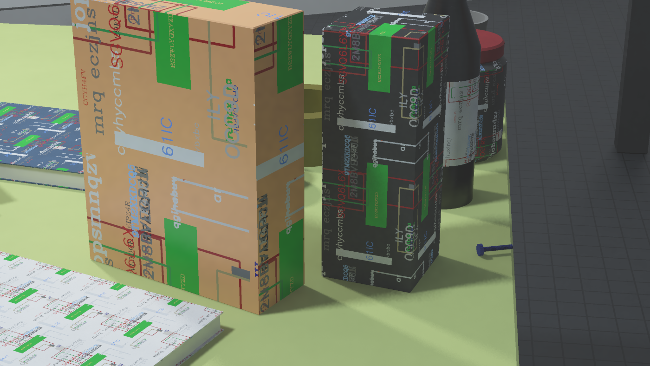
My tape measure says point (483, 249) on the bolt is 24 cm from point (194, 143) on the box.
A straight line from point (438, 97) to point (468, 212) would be 17 cm long.
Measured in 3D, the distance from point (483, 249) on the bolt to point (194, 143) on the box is 24 cm.
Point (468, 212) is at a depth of 96 cm.
